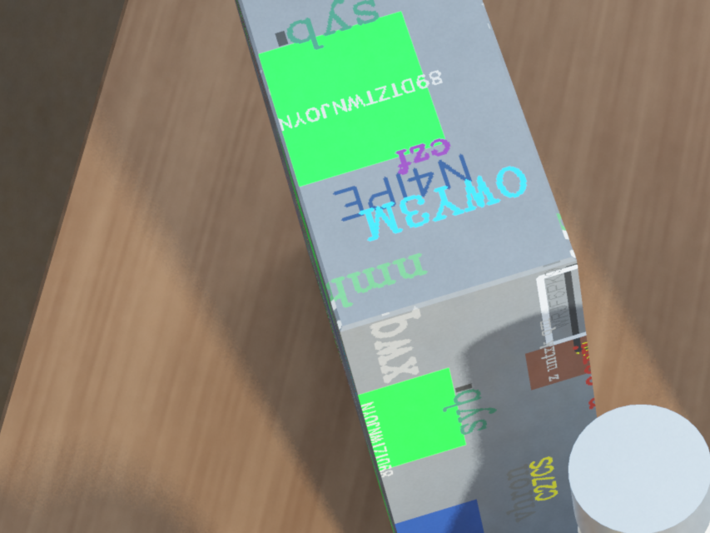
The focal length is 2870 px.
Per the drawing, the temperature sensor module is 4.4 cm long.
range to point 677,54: 92.8 cm
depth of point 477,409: 67.6 cm
